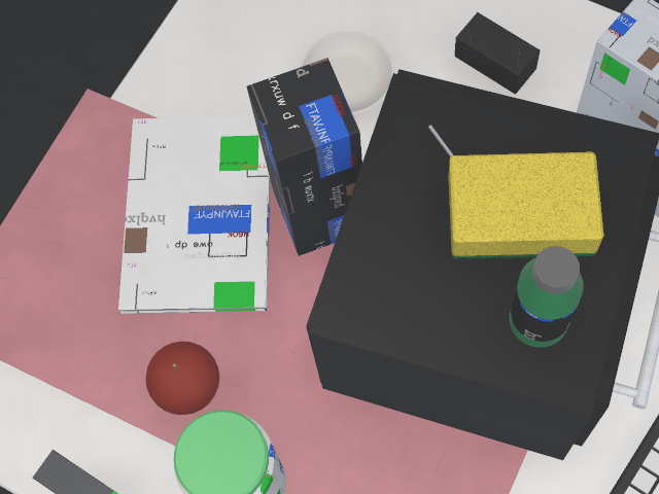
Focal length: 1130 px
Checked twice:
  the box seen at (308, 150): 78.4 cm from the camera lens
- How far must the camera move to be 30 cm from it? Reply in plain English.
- That would be 48.4 cm.
